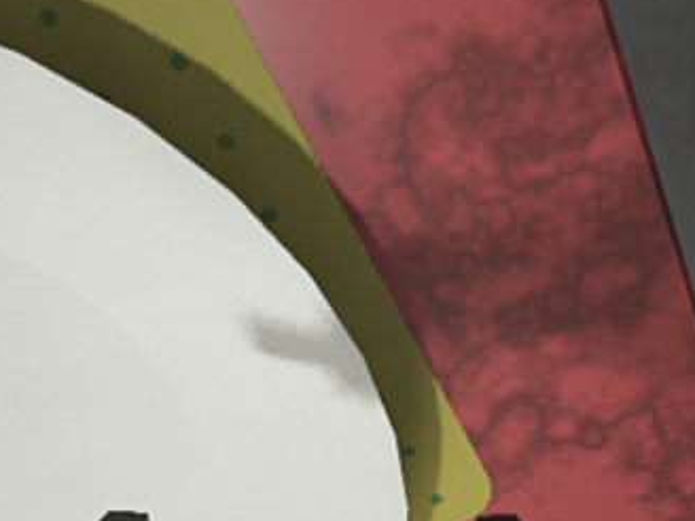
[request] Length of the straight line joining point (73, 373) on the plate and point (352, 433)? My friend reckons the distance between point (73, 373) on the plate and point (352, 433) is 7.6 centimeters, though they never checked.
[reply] ~7 centimeters
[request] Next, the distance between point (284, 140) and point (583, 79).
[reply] ~6.2 centimeters
